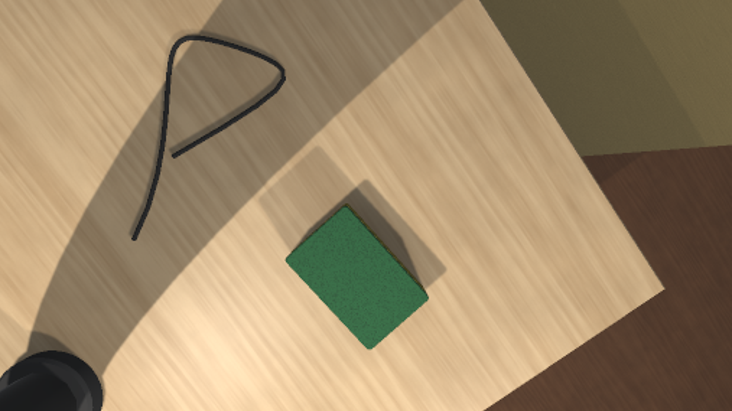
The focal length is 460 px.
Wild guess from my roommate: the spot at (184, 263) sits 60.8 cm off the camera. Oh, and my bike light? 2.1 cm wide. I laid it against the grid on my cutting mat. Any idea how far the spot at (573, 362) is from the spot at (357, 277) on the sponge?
That's roughly 102.4 cm.
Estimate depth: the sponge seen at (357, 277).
Around 39.6 cm.
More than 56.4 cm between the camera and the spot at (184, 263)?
no
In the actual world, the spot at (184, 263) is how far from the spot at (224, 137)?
Just about 12.3 cm.
